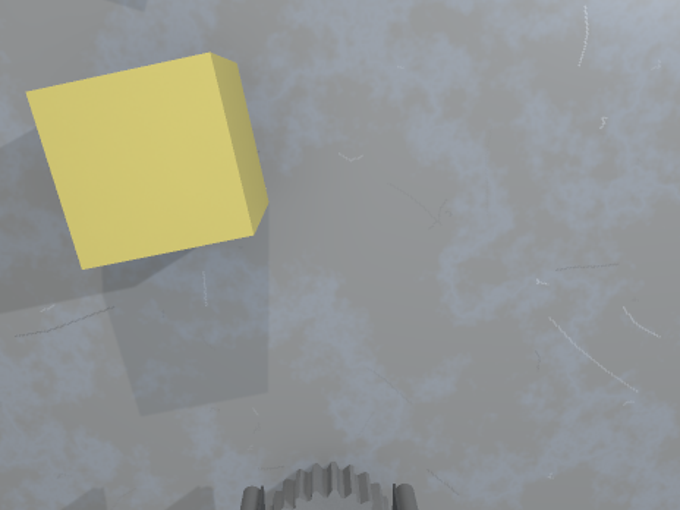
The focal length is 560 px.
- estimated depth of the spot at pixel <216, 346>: 204 millimeters.
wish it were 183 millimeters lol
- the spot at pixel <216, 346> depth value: 204 millimeters.
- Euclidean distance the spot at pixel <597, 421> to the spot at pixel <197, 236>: 167 millimeters.
